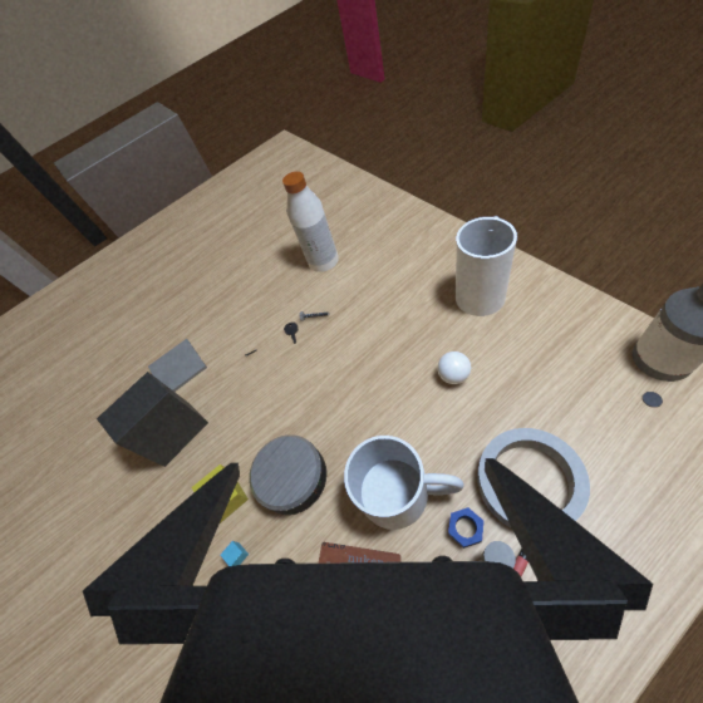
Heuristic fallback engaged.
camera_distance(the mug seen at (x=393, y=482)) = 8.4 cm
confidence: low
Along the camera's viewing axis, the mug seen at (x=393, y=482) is 44.2 cm out.
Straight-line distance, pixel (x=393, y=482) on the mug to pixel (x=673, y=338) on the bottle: 31.9 cm.
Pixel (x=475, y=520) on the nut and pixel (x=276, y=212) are 62.2 cm apart.
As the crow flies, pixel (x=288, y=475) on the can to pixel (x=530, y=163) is 223.5 cm.
